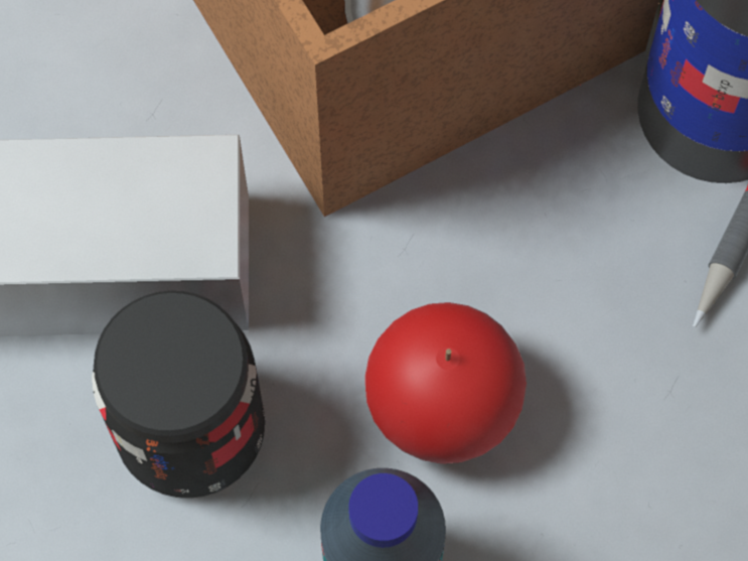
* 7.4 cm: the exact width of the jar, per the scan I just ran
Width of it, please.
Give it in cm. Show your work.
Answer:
Actual size = 7.4 cm (from the question)
No estimate is needed, so the answer is 7.4 cm.
